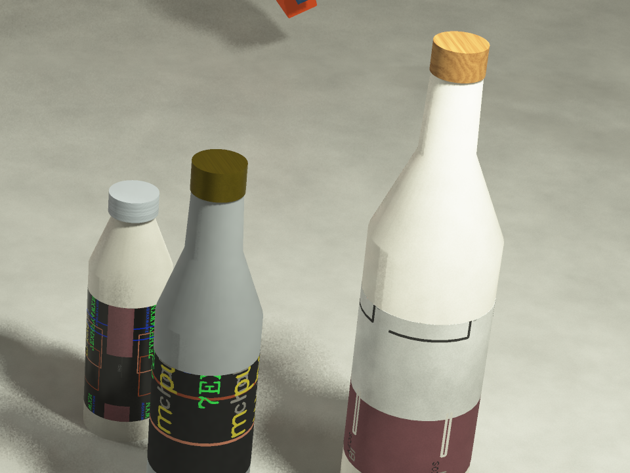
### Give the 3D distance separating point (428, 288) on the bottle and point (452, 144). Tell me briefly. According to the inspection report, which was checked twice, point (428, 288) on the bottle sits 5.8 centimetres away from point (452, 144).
According to the information above, 5.8 centimetres.

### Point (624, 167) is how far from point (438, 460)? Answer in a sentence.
I get 41.5 centimetres.

